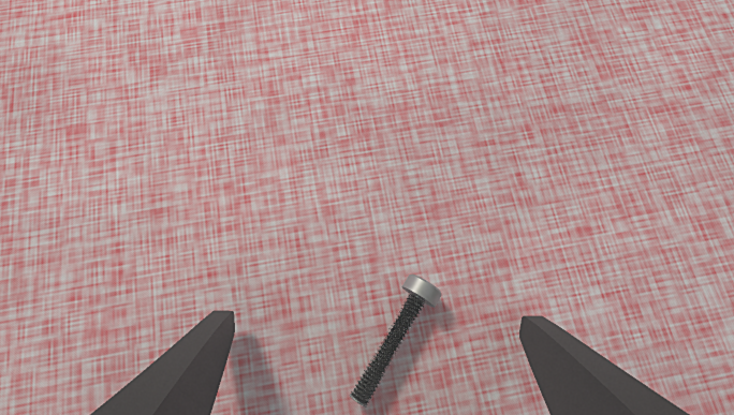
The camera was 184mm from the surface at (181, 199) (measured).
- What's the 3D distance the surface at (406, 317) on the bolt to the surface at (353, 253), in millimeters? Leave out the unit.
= 35
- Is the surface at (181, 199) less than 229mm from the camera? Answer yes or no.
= Yes.
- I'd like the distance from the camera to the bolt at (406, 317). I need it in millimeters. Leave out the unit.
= 165
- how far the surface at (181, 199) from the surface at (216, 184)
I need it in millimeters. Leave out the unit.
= 16
